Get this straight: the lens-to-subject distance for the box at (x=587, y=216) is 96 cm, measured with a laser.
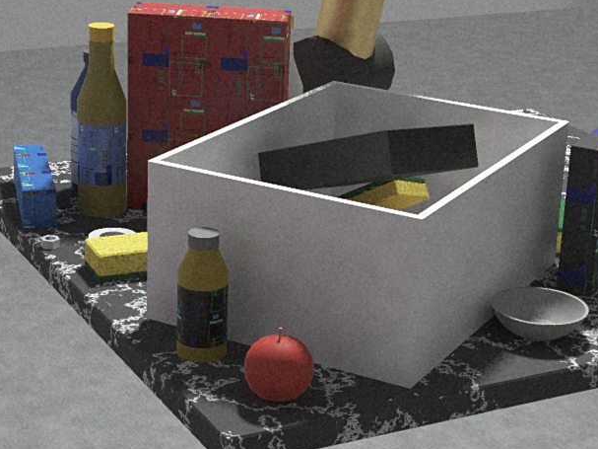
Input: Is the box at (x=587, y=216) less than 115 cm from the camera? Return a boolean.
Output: true
